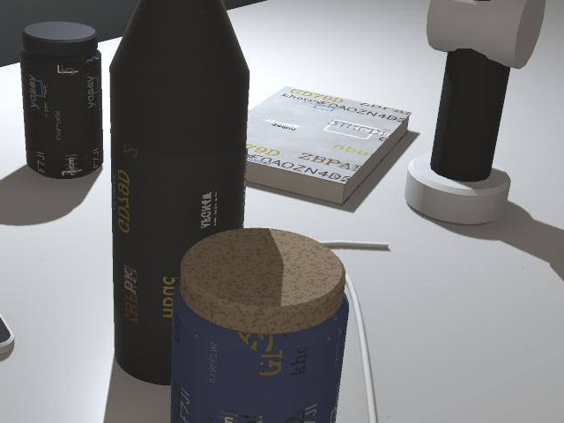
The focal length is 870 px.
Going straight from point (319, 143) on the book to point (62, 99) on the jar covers 9.6 in.
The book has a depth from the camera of 33.3 in.
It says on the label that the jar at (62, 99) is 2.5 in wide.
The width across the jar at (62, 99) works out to 2.5 in.
